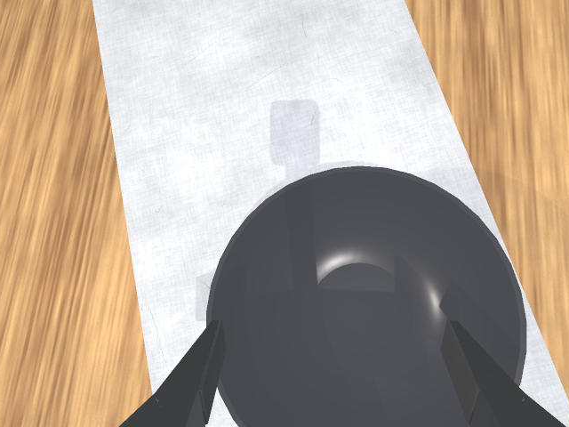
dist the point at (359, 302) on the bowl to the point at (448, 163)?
around 114 mm
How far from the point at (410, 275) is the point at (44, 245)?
around 269 mm
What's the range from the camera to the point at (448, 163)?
around 271 mm
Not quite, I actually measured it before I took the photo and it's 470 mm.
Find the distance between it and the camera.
470 mm
